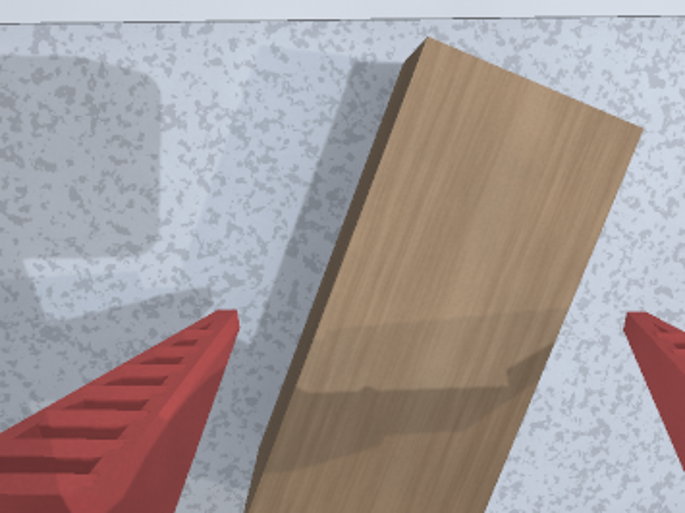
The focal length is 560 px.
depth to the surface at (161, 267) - 6.9 in
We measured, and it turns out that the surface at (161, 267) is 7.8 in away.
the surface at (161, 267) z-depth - 7.8 in
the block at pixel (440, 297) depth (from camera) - 5.9 in
